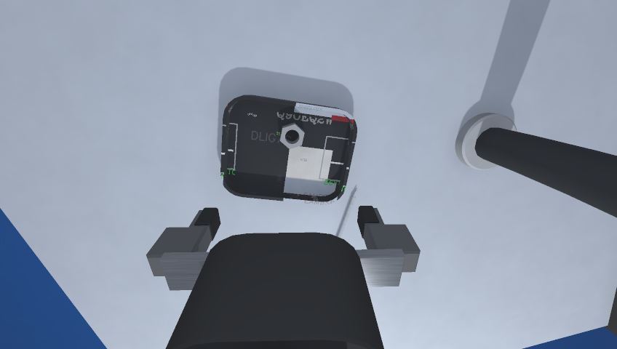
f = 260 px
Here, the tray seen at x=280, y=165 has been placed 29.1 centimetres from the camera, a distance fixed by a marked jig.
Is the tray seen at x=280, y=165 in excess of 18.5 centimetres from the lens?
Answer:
Yes.
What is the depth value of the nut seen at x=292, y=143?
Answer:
27.3 centimetres.
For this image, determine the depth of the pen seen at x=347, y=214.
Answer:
31.7 centimetres.
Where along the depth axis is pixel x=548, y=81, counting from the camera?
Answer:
29 centimetres.
